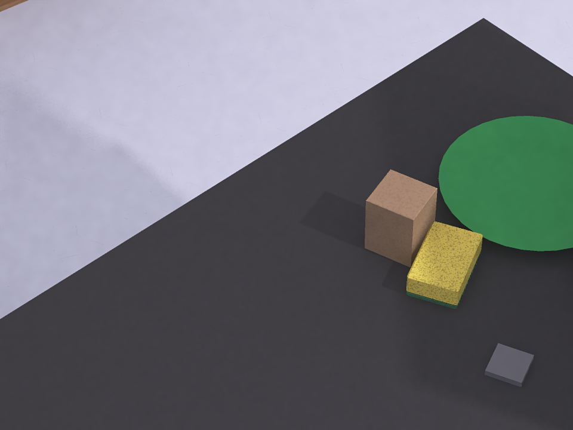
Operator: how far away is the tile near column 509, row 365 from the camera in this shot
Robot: 1.88m
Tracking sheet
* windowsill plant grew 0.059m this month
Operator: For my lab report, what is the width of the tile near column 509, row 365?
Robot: 0.05m
